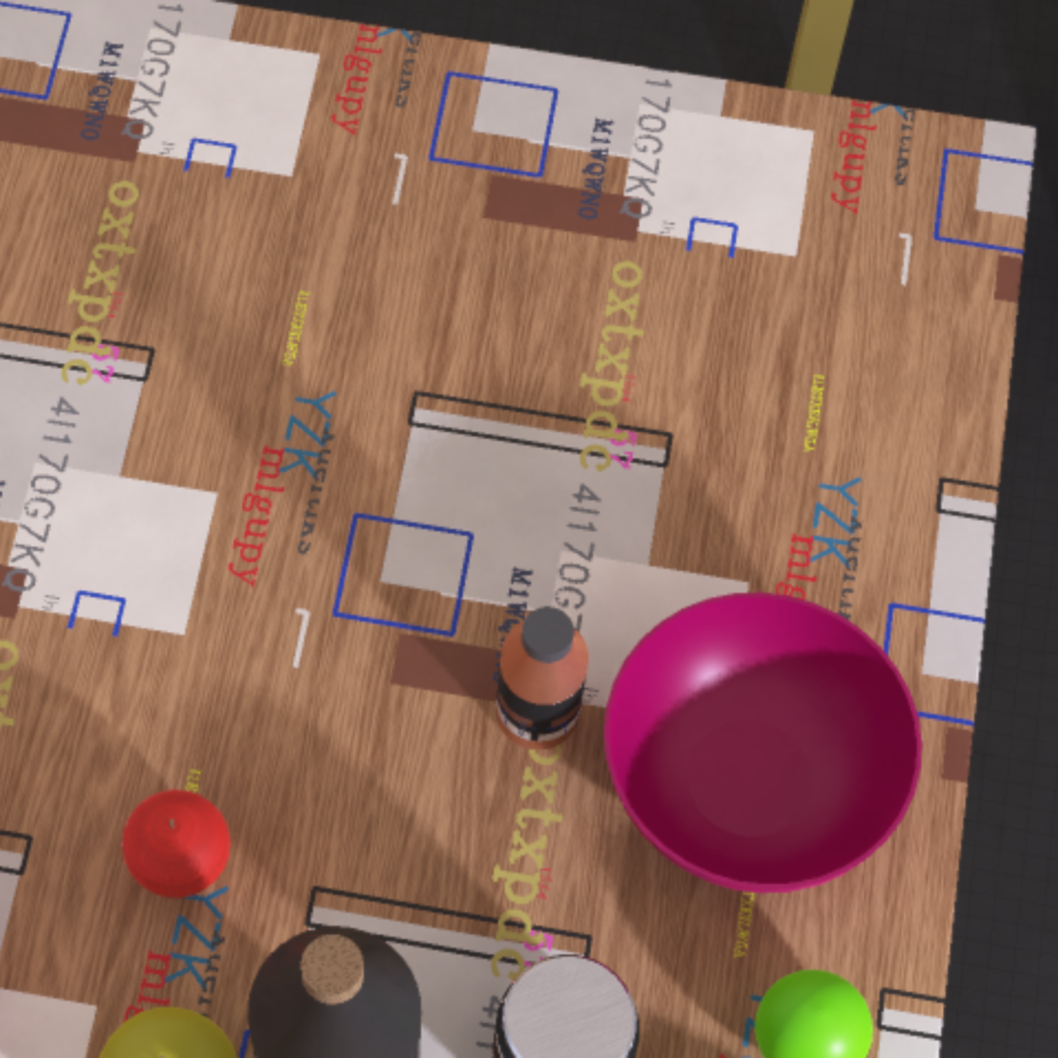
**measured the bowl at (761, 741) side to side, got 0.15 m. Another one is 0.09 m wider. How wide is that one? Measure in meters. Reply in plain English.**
That comes to 0.24 m.

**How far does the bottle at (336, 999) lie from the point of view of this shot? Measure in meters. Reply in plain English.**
1.12 m from the camera.

